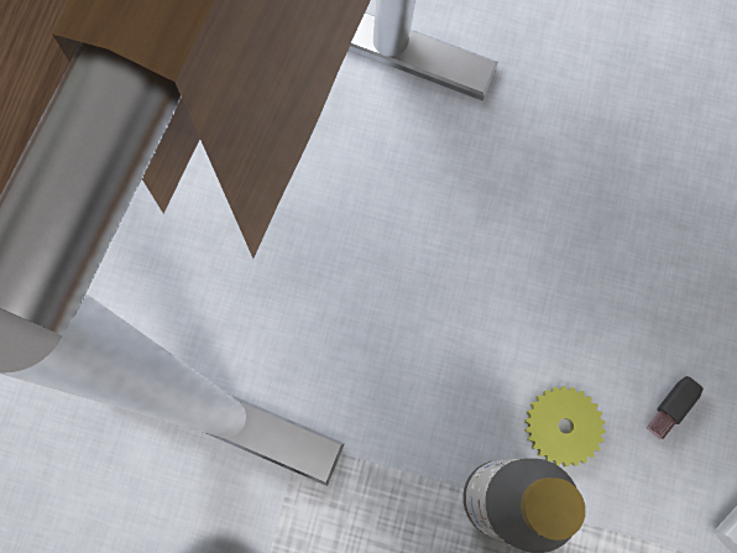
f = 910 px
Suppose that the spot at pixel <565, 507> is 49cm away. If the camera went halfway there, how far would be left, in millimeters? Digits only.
245
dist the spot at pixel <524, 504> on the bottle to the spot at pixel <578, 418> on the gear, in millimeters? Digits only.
177
